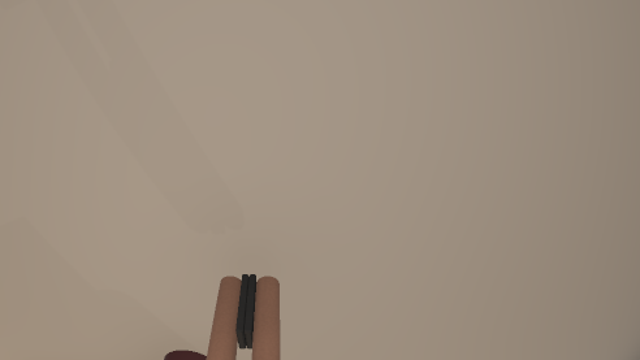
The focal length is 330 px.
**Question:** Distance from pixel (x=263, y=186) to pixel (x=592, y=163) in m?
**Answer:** 0.165 meters.

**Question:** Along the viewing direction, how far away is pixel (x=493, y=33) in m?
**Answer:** 0.098 meters.

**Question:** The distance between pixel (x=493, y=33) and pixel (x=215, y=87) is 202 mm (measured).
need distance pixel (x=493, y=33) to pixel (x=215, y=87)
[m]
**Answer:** 0.202 meters.

